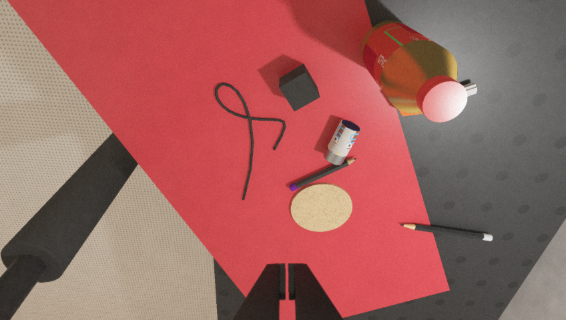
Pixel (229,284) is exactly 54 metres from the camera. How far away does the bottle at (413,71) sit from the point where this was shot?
roughly 0.249 metres
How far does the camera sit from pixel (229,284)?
About 0.569 metres, going by the photo. Is 54 metres a typo?
